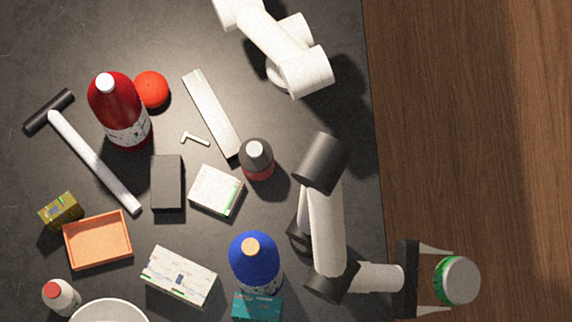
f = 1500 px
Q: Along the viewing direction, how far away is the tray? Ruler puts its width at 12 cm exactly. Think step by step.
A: Real span: about 12.0 cm (from the question)
Edges: (67, 248), (127, 232)
Apparent span = sqrt((127 - 67)^2 + (248 - 232)^2) = 62 px
Depth = focal length * real span / apparent span = 1500 * 12.0 / 62 = 290.3 cm
